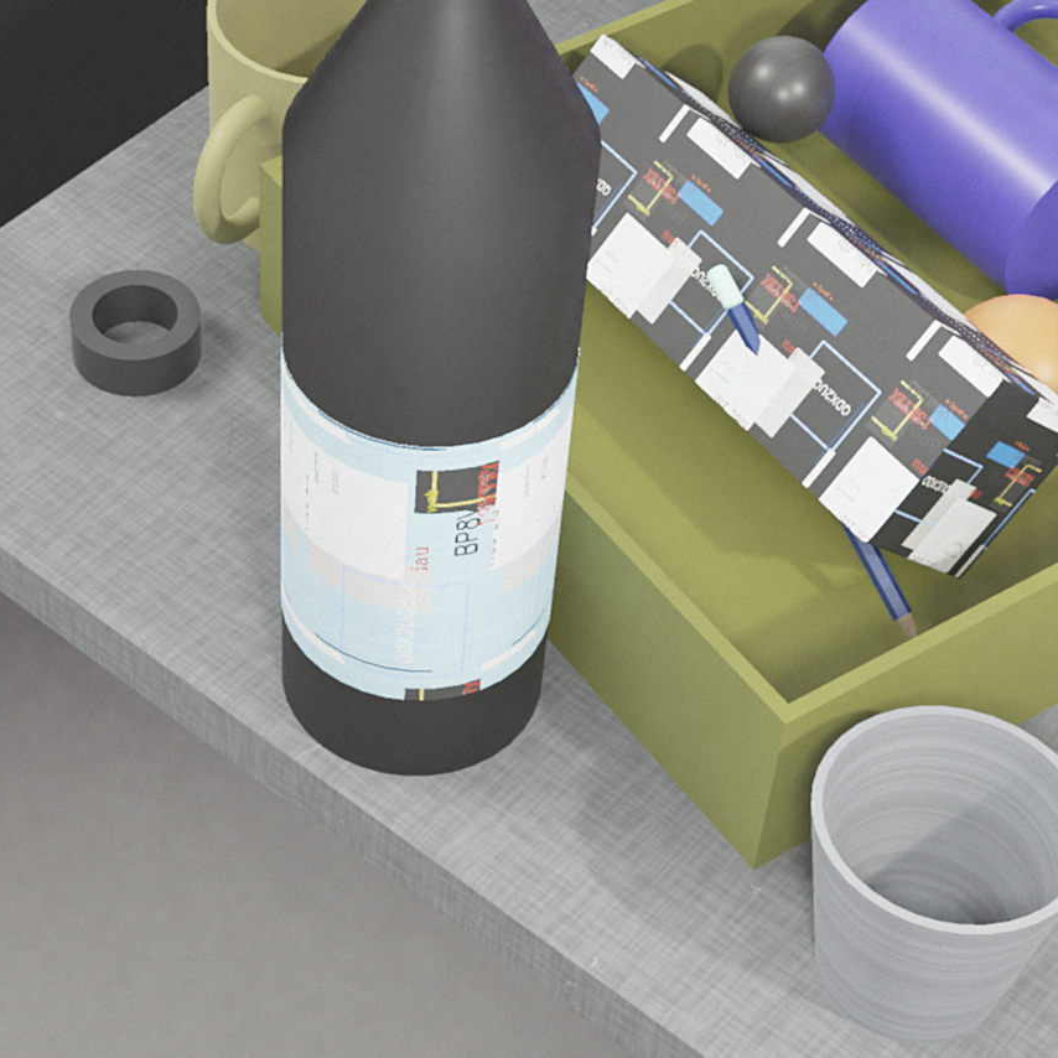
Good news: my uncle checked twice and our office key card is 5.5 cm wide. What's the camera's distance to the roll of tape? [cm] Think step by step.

Physical span ≈ 4.7 cm
Endpoints: (71, 333), (200, 333)
Span in pixels = 200 − 71 = 129 px
Focal length ≈ 2750 px
Depth = focal length × physical span / span in pixels = 2750 × 4.7 / 129 = 100.2 cm
